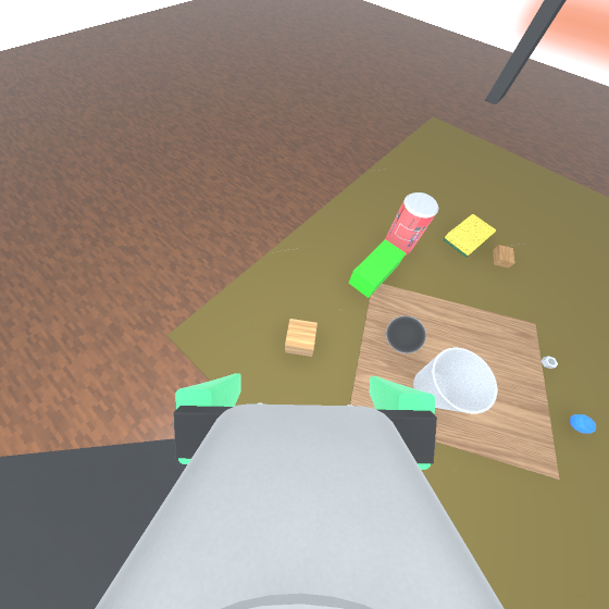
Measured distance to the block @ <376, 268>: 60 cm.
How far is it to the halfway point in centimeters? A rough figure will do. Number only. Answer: 30
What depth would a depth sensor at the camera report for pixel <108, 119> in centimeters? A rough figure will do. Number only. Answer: 245
